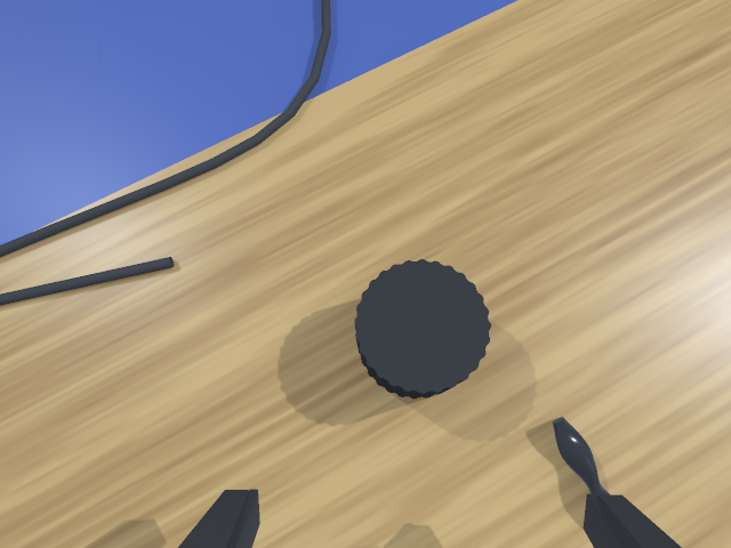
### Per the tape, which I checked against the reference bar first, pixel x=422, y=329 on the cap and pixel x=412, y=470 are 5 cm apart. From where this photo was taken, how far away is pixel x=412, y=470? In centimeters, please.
15.6 centimeters

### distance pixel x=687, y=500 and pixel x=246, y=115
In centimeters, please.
20.9 centimeters

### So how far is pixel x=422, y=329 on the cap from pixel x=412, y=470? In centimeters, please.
5 centimeters

